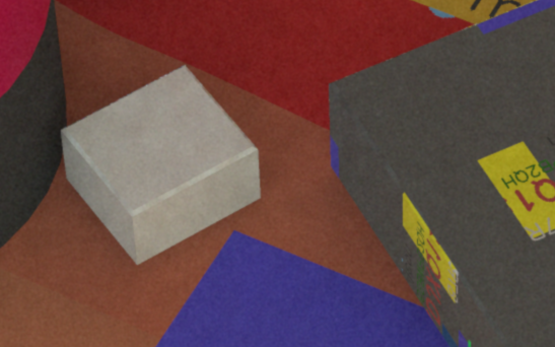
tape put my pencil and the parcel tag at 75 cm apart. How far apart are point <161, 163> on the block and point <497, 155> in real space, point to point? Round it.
~6 cm

